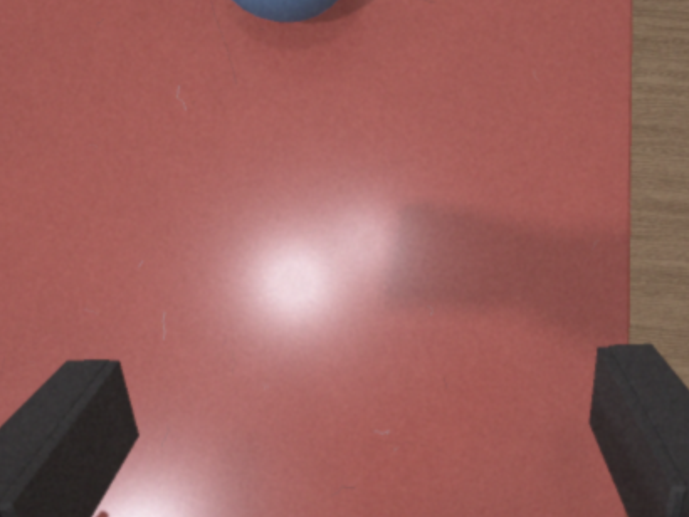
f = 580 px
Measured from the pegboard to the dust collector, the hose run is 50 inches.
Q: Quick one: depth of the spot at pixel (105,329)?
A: I'd estimate 9 inches.
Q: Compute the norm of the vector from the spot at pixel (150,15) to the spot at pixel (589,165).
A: Estimated: 7.4 inches.
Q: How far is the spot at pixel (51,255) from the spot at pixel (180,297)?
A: Roughly 2 inches.
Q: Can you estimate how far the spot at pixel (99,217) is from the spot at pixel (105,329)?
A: Roughly 1.7 inches in a straight line.
